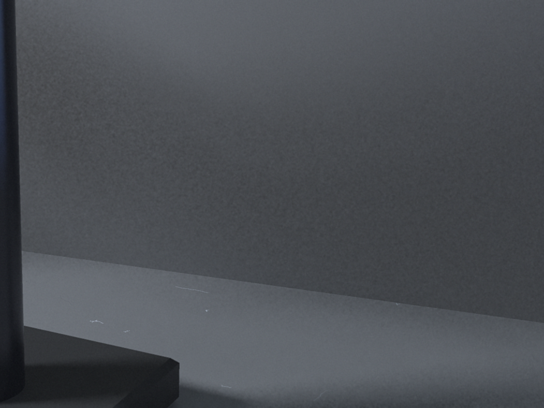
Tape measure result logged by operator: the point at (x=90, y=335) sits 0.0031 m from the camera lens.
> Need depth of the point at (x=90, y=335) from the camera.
That 0.0031 m doesn't fit this picture. I'd estimate 0.39 m.
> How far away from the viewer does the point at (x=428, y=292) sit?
0.423 m
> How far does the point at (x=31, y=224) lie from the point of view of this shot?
0.457 m
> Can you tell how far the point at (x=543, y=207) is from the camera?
0.403 m
